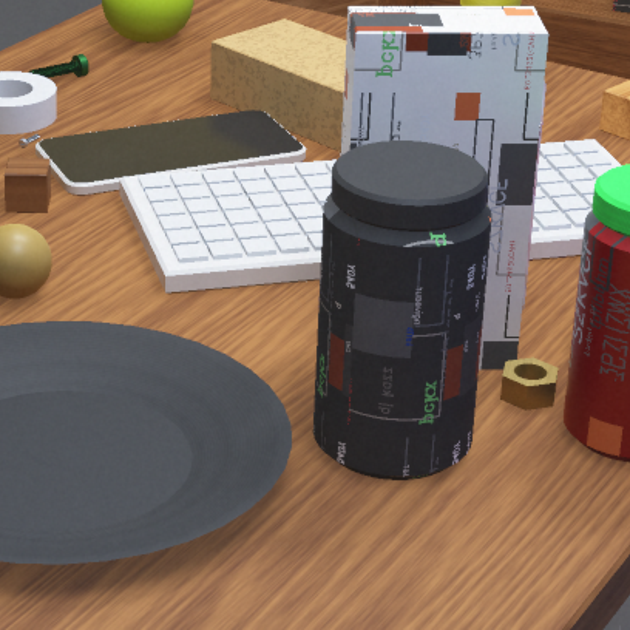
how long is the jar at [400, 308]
0.152m
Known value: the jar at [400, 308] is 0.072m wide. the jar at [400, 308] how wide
0.072m
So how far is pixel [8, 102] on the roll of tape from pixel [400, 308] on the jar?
0.465m
